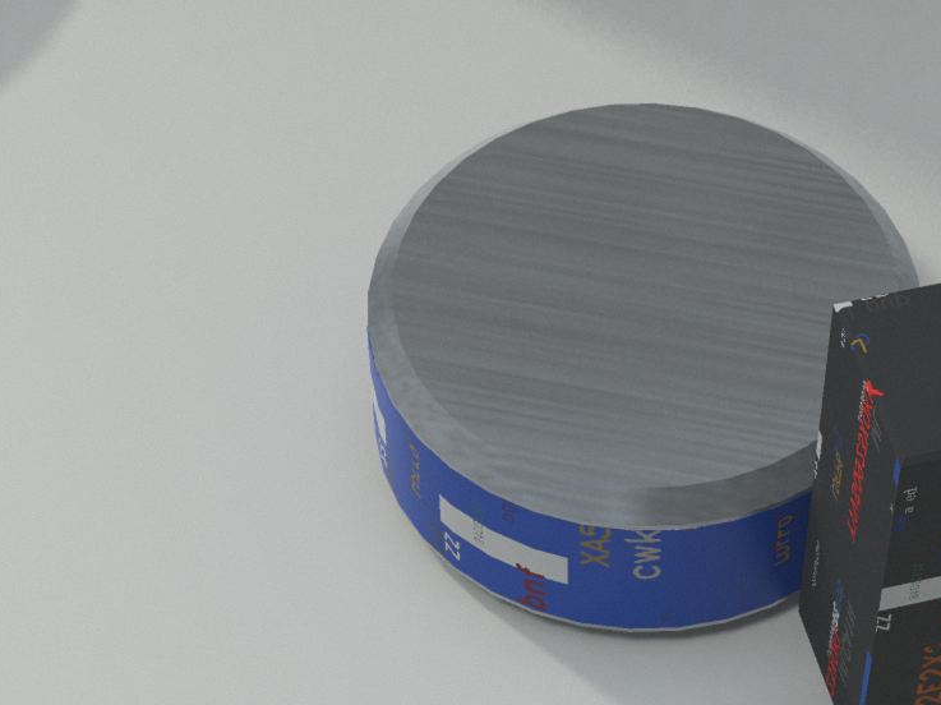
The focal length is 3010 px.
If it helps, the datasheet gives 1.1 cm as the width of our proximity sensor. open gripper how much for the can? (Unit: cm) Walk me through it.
Depth ≈ 45.2 cm
Edge pixels: (375, 262), (818, 434)
Size in the image = sqrt((818 - 375)^2 + (434 - 262)^2) = 475 px
True size = depth * size in the image / focal length = 45.2 * 475 / 3010 = 7.1 cm
